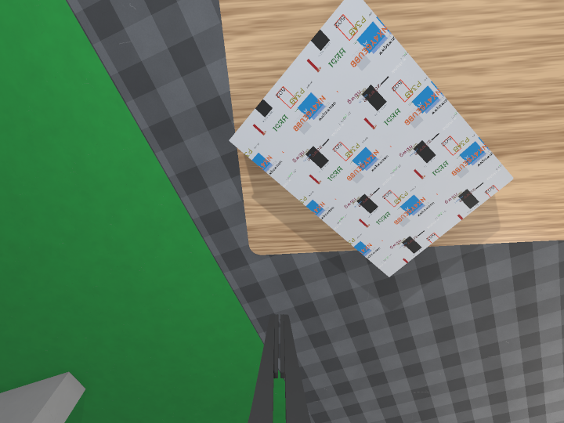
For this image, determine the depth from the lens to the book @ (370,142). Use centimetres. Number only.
21.9
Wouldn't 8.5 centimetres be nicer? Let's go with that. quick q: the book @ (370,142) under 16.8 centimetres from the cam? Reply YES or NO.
NO.
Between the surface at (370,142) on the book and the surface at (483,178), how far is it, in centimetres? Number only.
9.2
